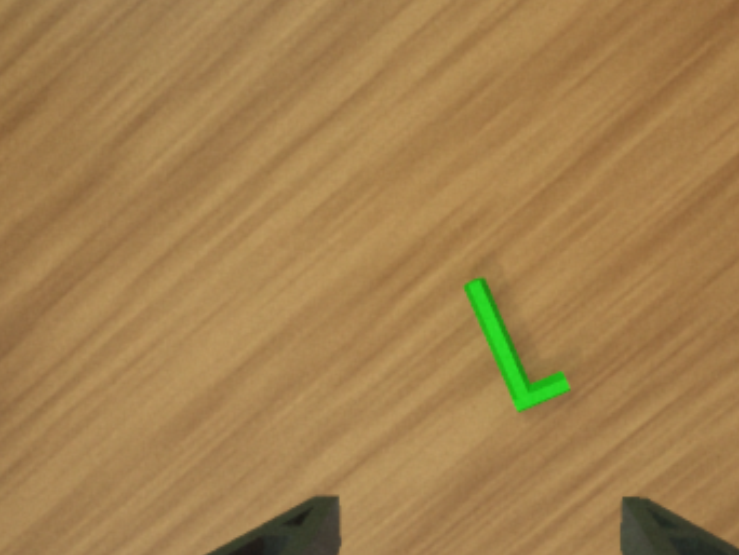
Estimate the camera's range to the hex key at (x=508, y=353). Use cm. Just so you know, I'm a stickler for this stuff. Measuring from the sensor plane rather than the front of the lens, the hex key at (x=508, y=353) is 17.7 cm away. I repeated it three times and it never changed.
17.7 cm.
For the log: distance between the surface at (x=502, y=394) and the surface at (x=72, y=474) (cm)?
11 cm.
